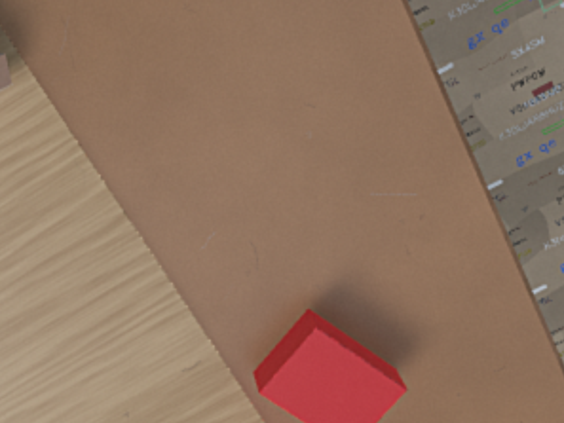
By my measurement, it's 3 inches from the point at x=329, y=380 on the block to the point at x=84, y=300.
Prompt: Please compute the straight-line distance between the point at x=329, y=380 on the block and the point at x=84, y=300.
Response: 3 inches

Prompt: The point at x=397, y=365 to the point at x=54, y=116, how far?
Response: 5.1 inches

